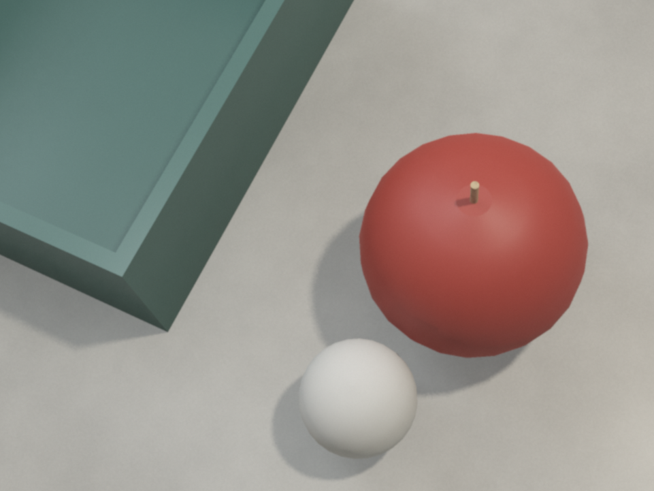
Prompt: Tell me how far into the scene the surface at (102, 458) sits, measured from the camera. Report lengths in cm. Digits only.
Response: 35.2

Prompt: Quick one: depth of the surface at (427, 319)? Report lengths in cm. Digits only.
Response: 30.7

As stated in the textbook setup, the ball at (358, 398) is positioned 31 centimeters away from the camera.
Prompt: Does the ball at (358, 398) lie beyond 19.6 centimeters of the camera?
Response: yep

